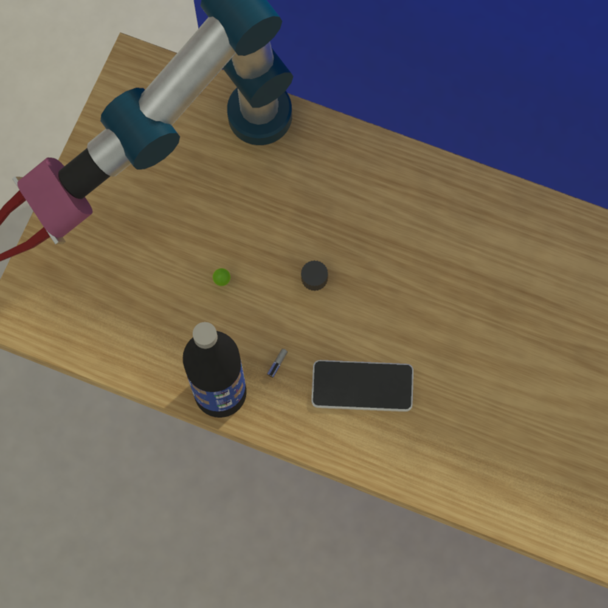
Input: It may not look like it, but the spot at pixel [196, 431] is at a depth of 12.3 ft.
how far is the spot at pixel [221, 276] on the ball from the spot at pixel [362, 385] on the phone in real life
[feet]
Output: 1
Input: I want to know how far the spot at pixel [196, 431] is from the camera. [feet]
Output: 12.3
